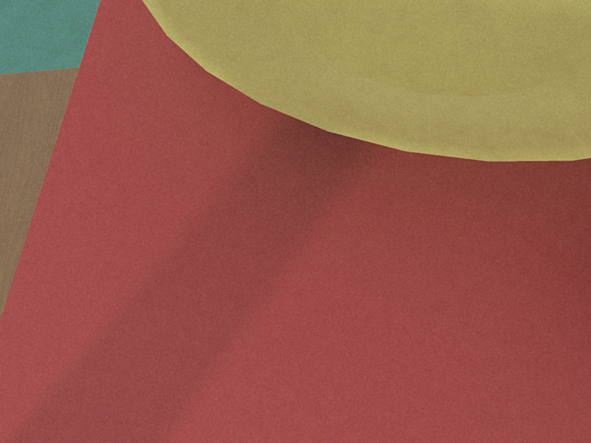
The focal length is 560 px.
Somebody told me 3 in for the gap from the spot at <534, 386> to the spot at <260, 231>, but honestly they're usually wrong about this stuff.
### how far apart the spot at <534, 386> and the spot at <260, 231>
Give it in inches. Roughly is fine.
My estimate is 2 in.

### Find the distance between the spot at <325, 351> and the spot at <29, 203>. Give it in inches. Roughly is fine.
Close to 17 in.

